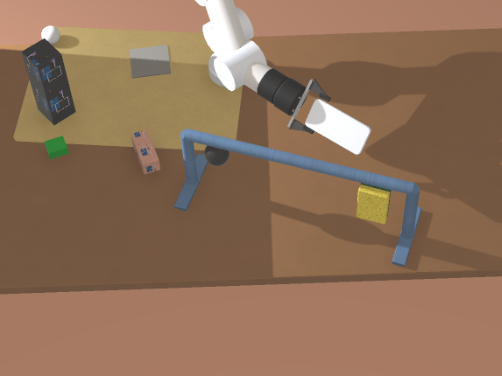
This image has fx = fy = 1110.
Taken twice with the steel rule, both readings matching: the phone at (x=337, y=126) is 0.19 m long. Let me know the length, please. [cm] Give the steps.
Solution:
Actual size = 19.0 cm (your figure)
No estimate is needed, so the answer is 19.0 cm.
